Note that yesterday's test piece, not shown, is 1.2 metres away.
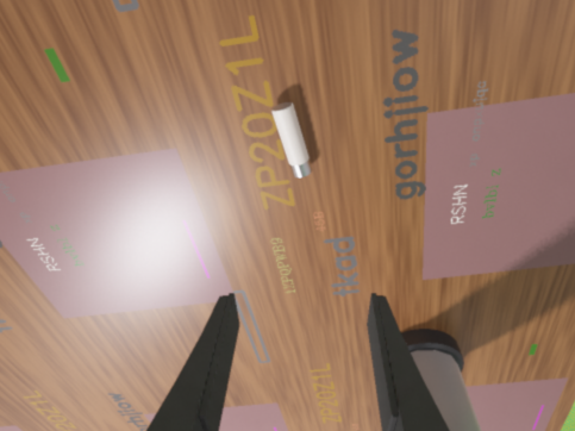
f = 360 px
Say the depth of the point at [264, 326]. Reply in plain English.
I'd estimate 0.373 metres.
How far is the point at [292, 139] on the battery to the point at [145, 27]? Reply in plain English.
Around 0.107 metres.
